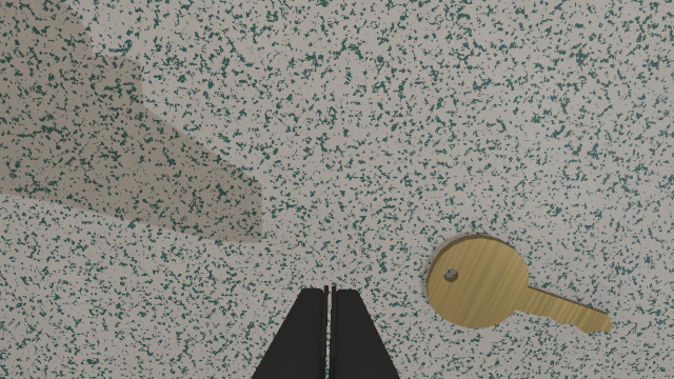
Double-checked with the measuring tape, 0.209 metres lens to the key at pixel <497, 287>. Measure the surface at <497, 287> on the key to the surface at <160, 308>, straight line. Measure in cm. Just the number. 12.4
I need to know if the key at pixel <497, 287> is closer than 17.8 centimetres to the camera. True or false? False.
